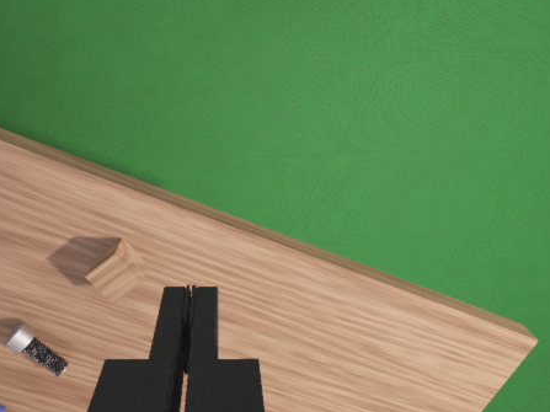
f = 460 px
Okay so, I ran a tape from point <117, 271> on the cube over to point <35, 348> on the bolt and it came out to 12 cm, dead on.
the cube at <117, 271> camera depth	34.7 cm
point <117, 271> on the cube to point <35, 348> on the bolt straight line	12 cm
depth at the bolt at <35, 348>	38.1 cm
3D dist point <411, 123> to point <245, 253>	98 cm
